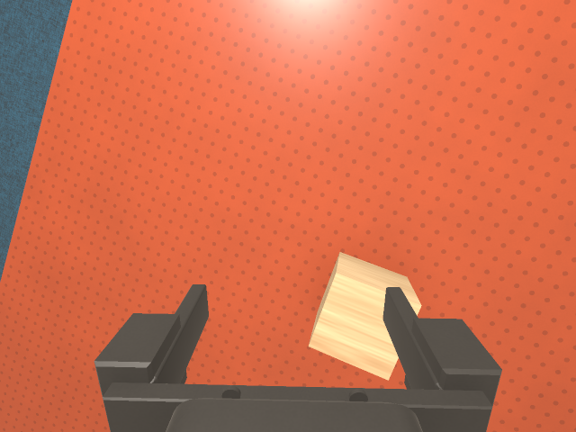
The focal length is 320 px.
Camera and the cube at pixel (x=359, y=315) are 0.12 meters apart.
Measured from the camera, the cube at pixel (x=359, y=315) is 0.12 meters away.
